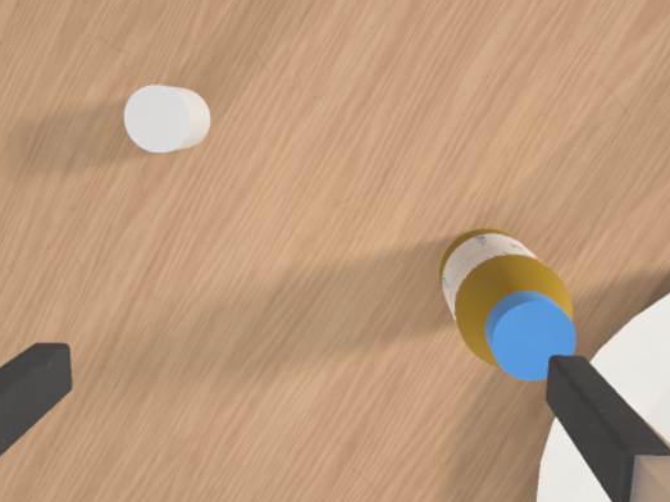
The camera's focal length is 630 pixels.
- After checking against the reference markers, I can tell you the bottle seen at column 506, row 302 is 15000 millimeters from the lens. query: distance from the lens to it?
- It looks closer to 232 millimeters, so I'd double-check that 15000 millimeters.
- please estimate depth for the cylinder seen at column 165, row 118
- 279 millimeters
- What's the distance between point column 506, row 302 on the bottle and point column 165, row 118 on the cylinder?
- 164 millimeters
